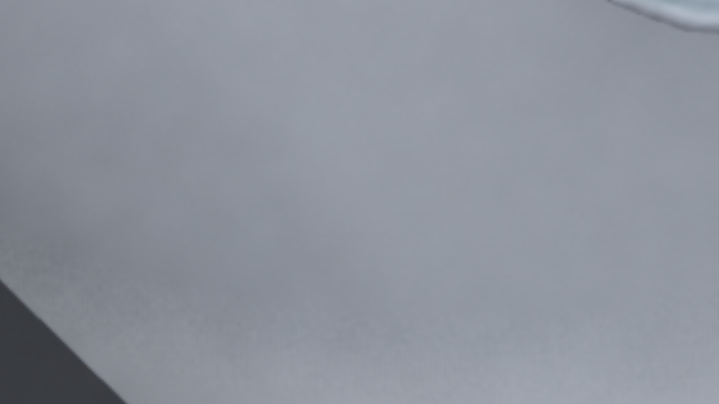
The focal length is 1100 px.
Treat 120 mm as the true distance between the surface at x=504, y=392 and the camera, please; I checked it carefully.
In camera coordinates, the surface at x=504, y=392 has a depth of 120 mm.
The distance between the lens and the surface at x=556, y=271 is 110 mm.
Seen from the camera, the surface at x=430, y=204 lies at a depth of 107 mm.
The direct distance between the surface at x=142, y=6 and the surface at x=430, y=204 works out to 33 mm.
